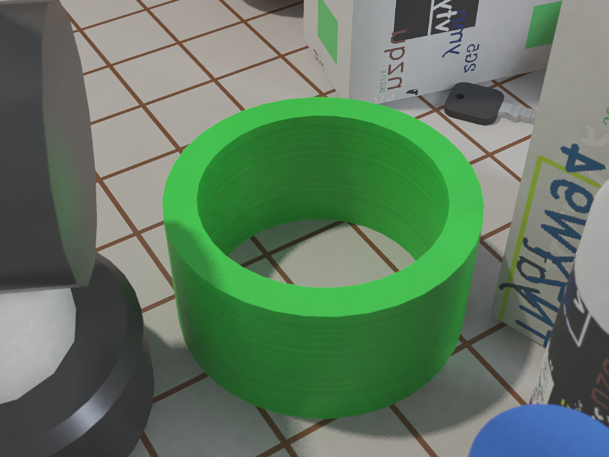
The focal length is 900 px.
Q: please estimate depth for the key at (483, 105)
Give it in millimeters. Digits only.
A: 375
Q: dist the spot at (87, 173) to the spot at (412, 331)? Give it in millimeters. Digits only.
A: 98
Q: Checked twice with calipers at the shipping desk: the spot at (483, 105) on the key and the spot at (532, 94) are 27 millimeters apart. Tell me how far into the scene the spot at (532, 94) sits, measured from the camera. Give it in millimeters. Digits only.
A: 388
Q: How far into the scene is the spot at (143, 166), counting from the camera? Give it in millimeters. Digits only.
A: 354
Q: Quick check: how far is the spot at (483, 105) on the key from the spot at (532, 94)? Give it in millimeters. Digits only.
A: 27
